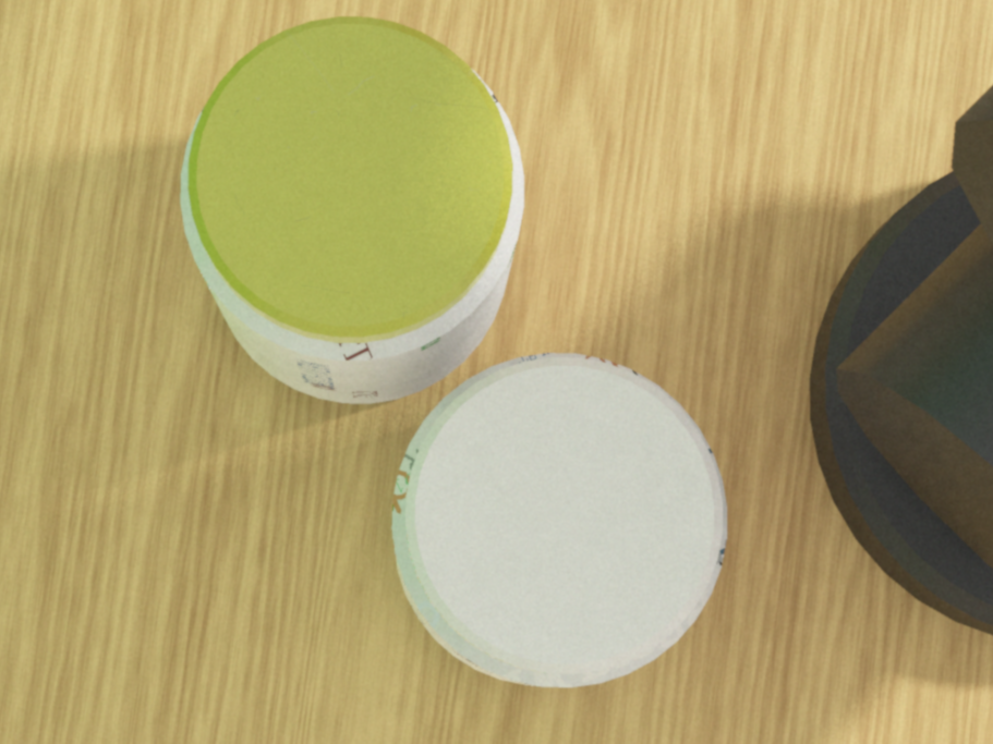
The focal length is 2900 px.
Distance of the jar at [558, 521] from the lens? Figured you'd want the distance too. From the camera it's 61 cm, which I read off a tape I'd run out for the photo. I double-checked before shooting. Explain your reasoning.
Depth = 61.0 cm (from the question)
Answer: 61.0 cm
